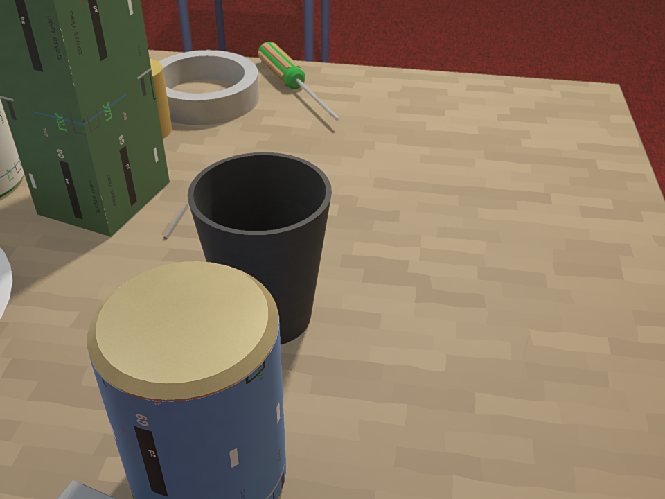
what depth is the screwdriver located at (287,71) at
0.64 m
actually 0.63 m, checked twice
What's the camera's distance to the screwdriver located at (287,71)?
0.63 m
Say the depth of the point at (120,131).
0.45 m
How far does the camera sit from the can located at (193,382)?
0.24 m
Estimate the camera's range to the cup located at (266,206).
0.4 m
